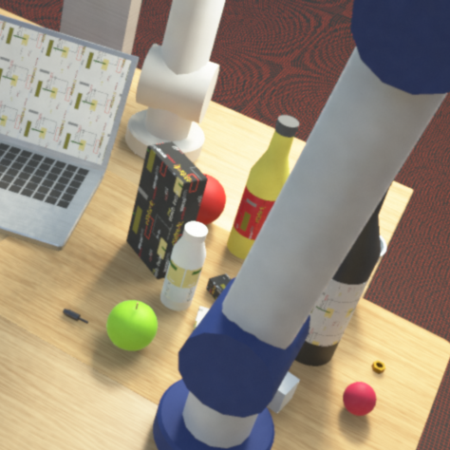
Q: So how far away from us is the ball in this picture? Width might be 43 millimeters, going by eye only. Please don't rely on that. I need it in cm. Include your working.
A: Real size ~ 4.1 cm
Endpoints: (343, 398), (376, 398)
Apparent size = 376 - 343 = 33 px
Focal length ~ 830 px
Distance = focal length * real size / apparent size = 830 * 4.1 / 33 = 103.1 cm
